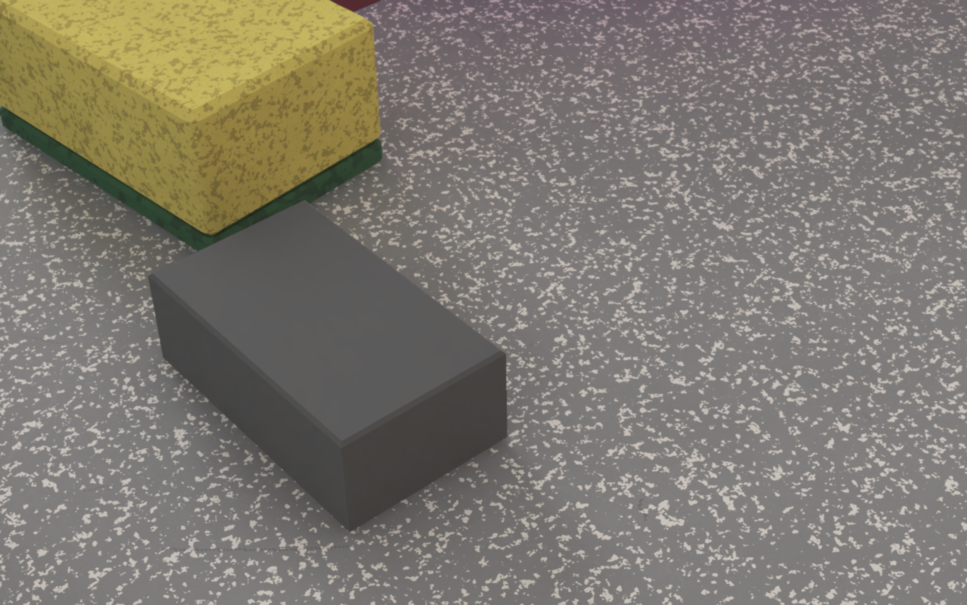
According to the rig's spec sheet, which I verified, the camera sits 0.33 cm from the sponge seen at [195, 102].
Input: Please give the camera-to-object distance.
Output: That 0.33 cm doesn't fit this picture. I'd estimate 37.7 cm.
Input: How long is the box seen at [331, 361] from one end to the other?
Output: close to 7.1 cm
